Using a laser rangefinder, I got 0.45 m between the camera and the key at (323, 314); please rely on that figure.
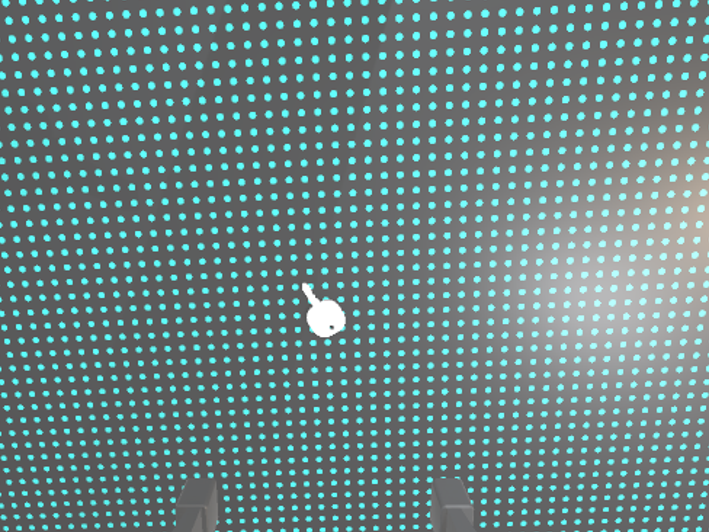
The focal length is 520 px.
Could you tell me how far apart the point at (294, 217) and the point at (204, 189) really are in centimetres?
7.7 cm
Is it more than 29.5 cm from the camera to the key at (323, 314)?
Yes
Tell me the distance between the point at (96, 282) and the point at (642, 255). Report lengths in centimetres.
46.5 cm
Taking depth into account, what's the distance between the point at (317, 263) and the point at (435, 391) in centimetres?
15.9 cm
